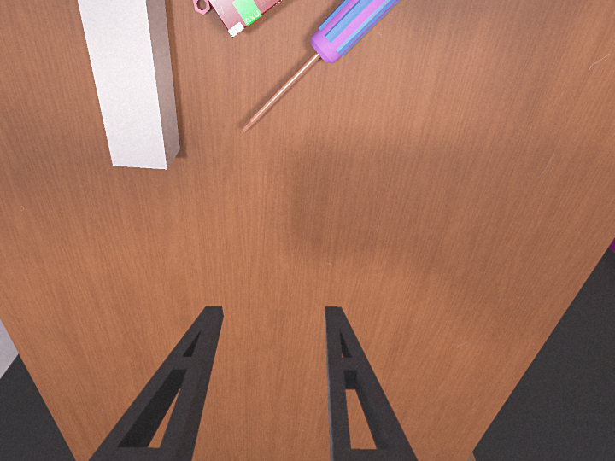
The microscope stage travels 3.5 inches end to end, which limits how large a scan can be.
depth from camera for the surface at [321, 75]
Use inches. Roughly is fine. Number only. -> 11
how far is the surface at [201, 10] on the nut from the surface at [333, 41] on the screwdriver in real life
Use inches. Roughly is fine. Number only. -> 3
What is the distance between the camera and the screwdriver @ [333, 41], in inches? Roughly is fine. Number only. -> 9
